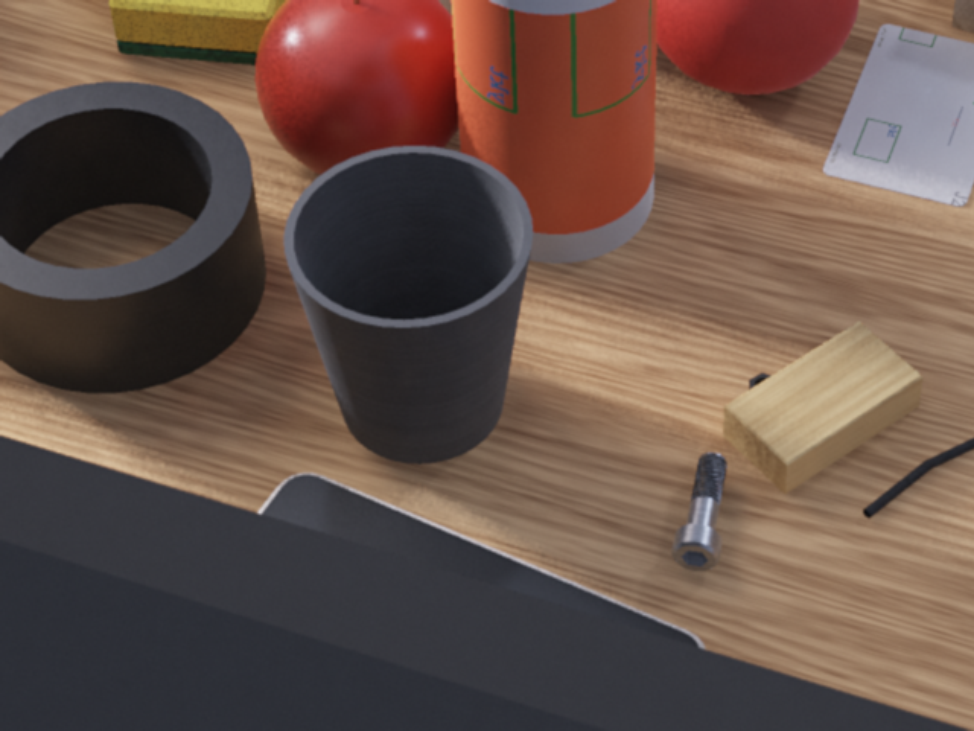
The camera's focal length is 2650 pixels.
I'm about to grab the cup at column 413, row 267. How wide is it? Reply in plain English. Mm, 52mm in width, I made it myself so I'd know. 52mm, going by the figure you gave.
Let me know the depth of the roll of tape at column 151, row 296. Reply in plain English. 632mm.
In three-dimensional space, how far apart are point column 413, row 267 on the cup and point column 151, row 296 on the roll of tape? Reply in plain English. It comes to 63mm.
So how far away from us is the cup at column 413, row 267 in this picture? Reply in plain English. The camera is 647mm from the cup at column 413, row 267.
